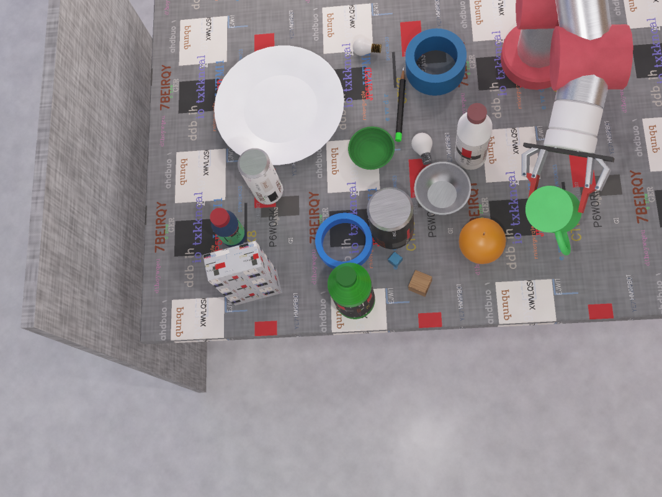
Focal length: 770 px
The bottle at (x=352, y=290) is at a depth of 1165 millimetres.
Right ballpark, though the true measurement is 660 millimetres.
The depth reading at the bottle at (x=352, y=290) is 660 millimetres.
